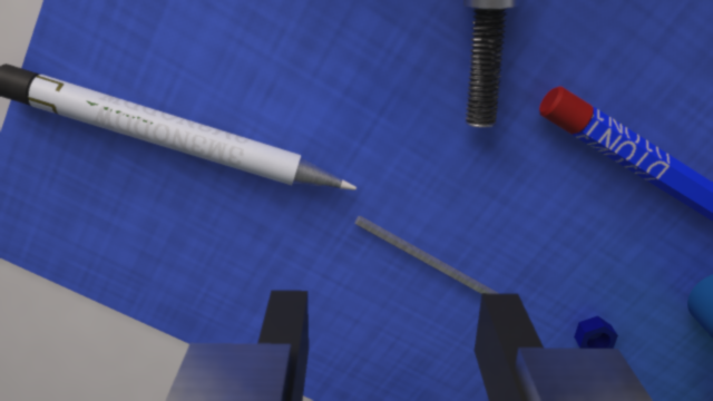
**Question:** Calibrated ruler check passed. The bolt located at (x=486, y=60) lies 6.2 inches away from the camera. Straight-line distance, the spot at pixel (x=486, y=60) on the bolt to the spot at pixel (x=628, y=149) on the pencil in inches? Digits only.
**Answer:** 2.2

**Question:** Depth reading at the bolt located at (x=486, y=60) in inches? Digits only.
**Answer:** 6.2

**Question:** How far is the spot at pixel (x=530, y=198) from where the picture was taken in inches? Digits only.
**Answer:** 7.4

